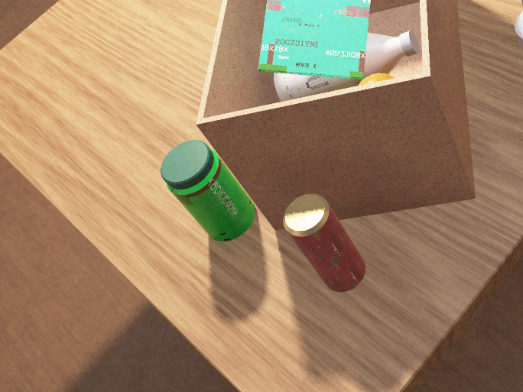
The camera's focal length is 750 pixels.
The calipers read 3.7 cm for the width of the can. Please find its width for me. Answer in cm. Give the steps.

Actual size = 3.7 cm (your figure)
No estimate is needed, so the answer is 3.7 cm.
